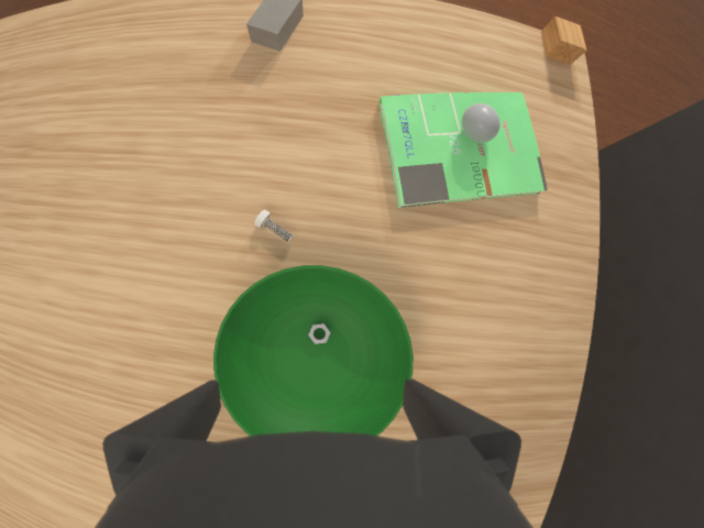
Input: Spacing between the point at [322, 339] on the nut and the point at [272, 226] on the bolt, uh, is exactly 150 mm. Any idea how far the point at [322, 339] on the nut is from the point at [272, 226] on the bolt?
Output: 150 mm
